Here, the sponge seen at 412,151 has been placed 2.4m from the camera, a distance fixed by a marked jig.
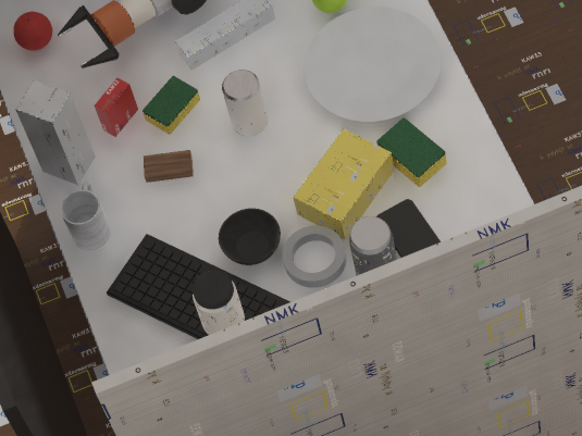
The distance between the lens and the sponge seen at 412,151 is 2.4m.
